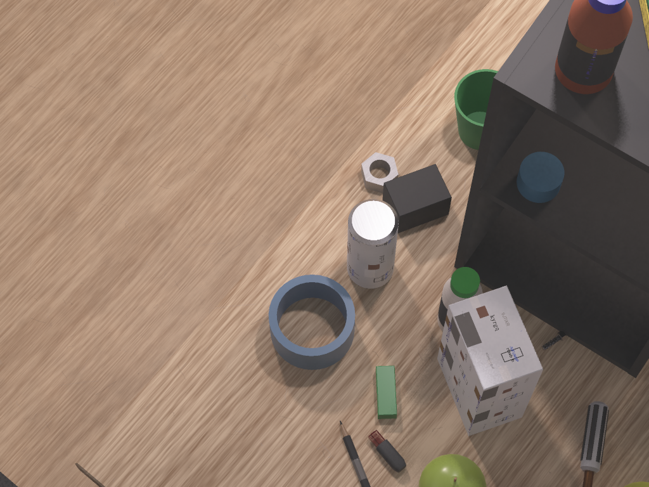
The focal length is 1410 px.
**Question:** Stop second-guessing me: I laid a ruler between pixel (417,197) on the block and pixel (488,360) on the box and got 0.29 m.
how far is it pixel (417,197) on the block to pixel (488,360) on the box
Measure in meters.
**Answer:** It's 0.29 m, as stated.

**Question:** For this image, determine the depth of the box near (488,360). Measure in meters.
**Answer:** The depth is 1.49 m.

